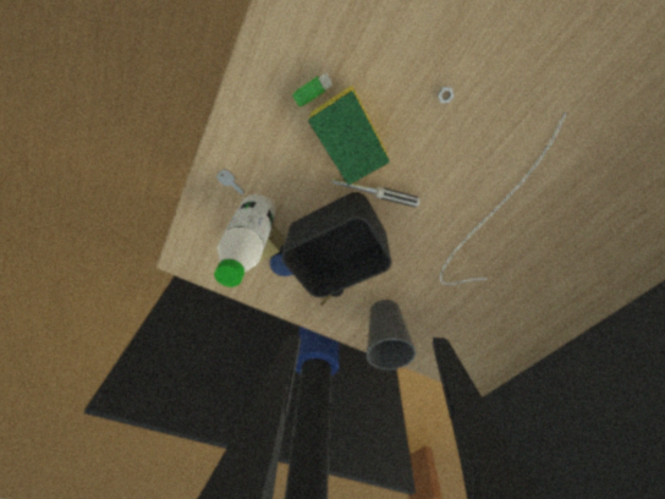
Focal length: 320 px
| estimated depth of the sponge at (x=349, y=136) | 38 cm |
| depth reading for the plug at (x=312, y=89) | 37 cm |
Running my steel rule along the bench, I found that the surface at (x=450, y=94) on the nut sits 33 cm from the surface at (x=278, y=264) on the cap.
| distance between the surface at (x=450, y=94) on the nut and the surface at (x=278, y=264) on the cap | 33 cm |
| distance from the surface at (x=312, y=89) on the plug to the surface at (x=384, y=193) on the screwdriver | 16 cm |
